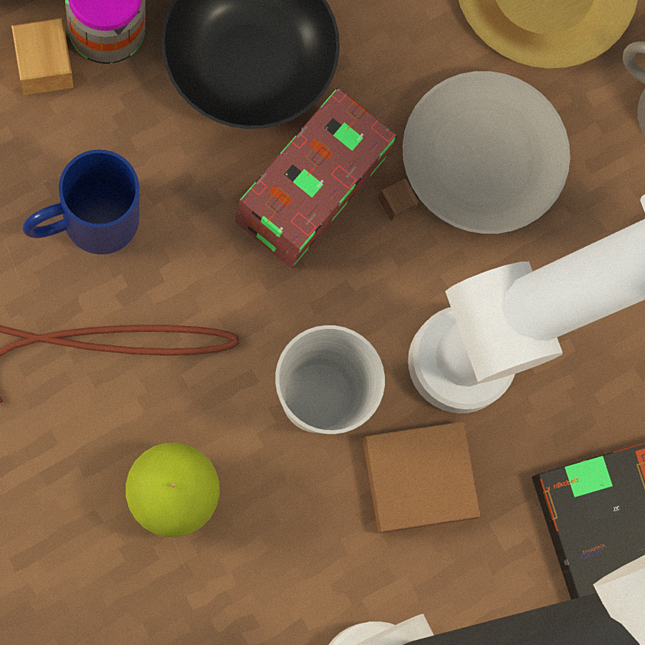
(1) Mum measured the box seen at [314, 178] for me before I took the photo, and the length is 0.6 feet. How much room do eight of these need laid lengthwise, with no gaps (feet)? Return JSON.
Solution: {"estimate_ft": 4.8}
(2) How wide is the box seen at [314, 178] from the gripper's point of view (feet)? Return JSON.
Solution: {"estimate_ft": 0.3}
